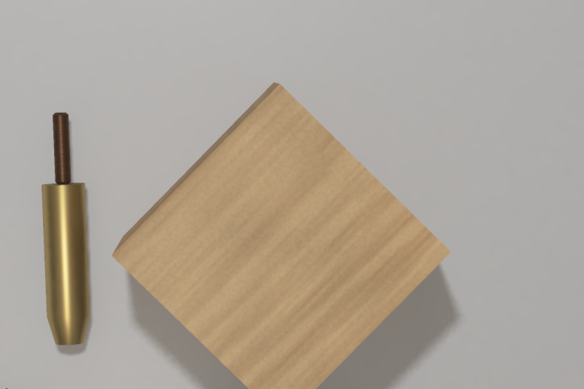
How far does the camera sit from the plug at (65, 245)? 52.7 cm.
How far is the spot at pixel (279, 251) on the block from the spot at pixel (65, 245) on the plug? 6.8 cm.
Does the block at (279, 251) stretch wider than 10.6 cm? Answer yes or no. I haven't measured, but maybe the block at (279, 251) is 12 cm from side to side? No.
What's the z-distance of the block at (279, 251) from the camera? 48.4 cm.
